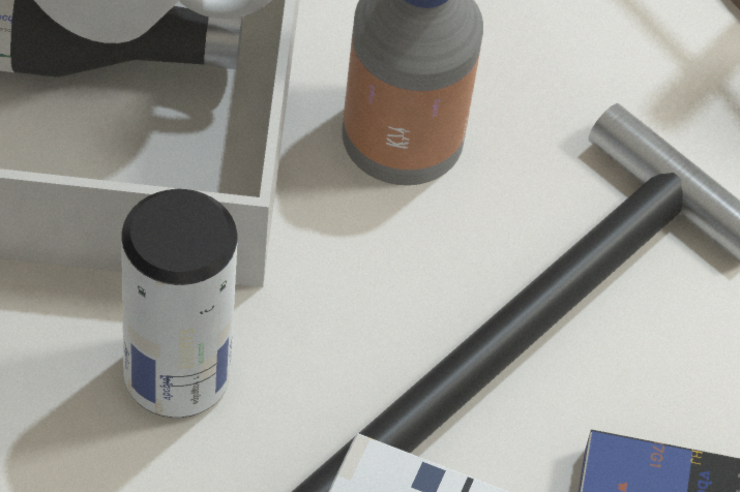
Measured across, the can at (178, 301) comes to 52 mm.
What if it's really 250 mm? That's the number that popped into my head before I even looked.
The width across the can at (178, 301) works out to 52 mm.
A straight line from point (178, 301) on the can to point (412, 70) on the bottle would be 188 mm long.
